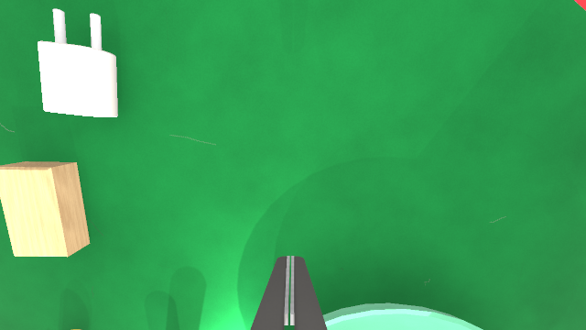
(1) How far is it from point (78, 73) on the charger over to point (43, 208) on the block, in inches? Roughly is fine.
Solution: 3 in
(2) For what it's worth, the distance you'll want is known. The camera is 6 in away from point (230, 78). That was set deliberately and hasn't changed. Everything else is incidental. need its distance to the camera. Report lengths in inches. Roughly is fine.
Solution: 6 in
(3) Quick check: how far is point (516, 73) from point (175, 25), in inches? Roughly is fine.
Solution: 9 in
